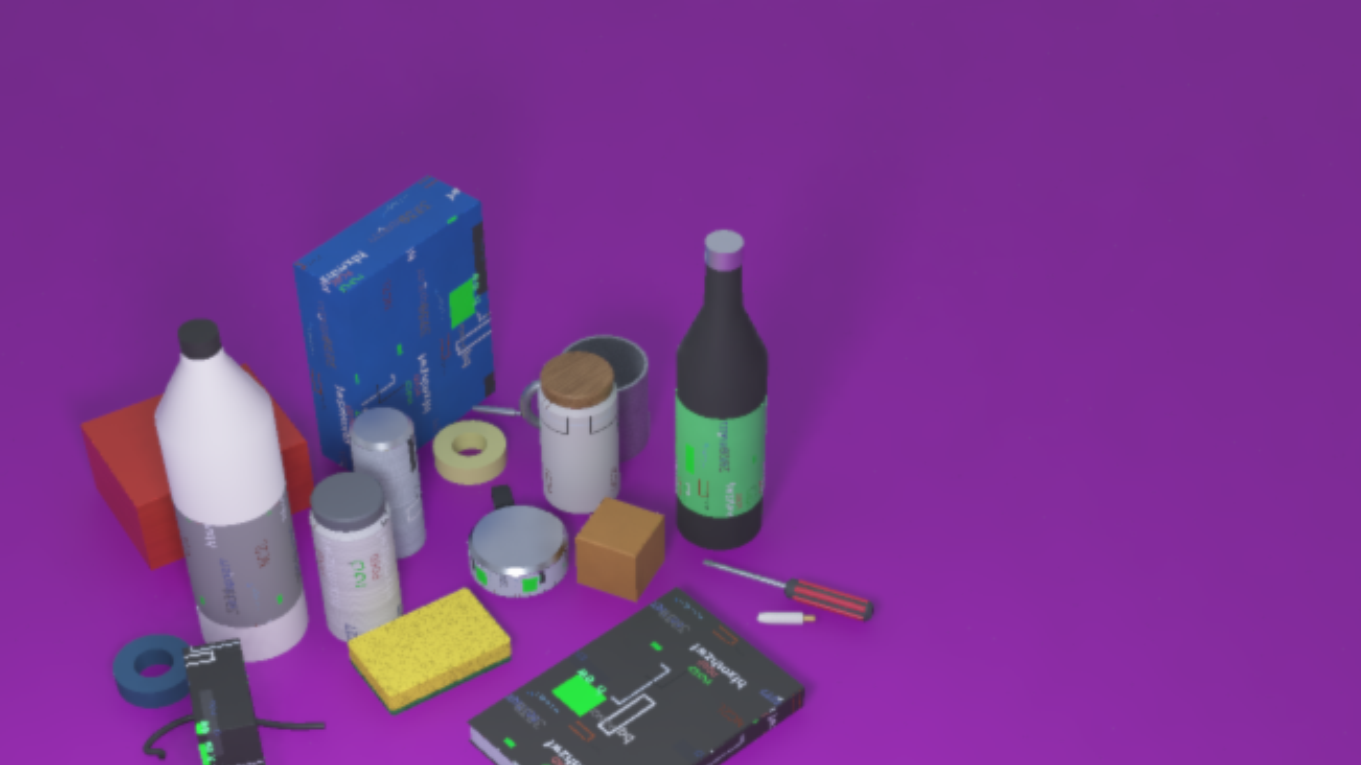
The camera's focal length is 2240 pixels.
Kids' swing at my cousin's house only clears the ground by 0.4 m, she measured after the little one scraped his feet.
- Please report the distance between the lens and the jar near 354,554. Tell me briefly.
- I'd estimate 1.78 m.
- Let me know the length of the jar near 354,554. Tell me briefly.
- 0.14 m, roughly.
